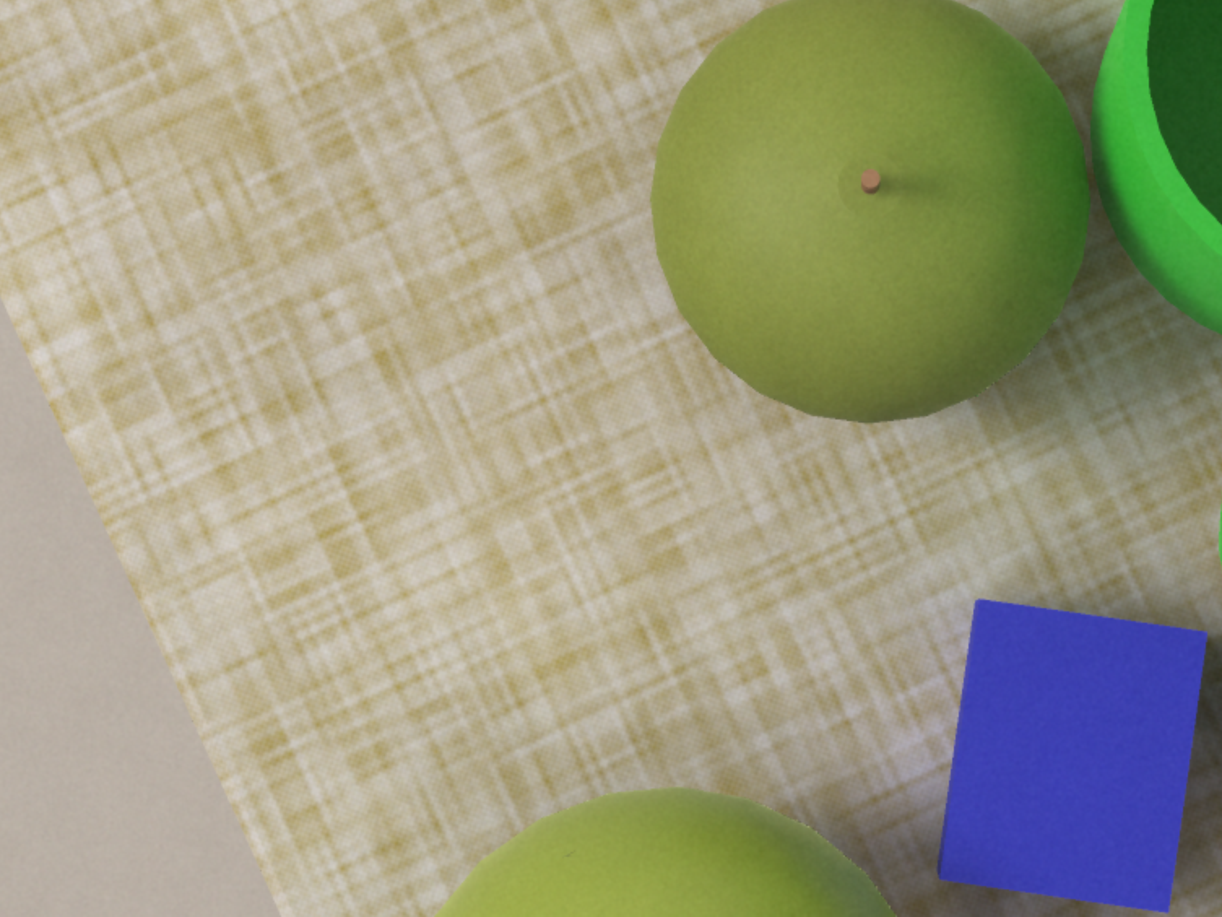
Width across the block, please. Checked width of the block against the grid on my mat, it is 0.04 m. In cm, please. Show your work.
Actual span ≈ 4.0 cm (as stated)
So the width is 4.0 cm.
